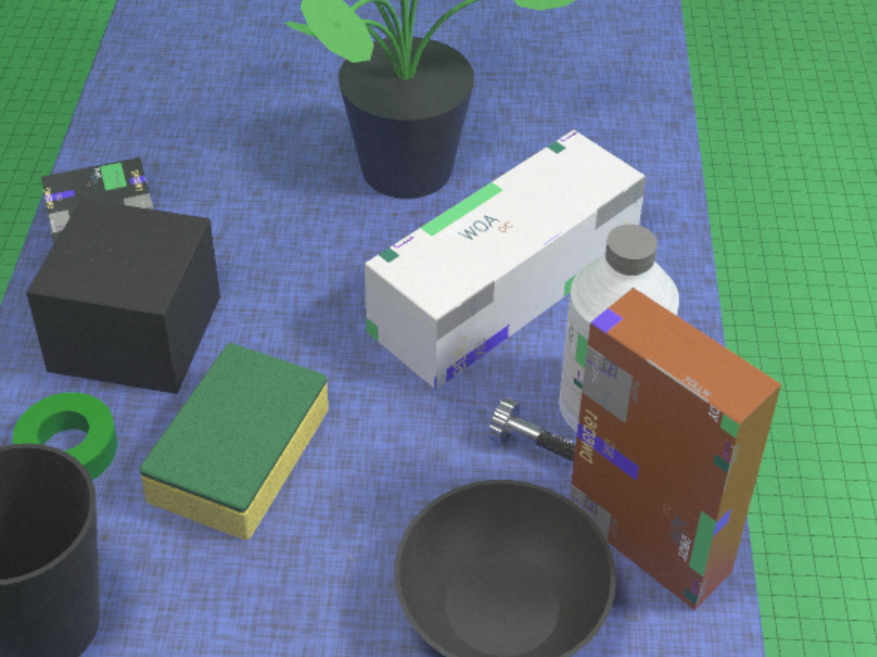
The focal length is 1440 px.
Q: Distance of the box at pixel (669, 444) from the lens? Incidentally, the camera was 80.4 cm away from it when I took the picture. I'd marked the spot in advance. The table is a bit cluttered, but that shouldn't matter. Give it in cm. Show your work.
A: Distance from the camera ≈ 80.4 cm (given)
There's nothing to calculate: the depth is 80.4 cm.
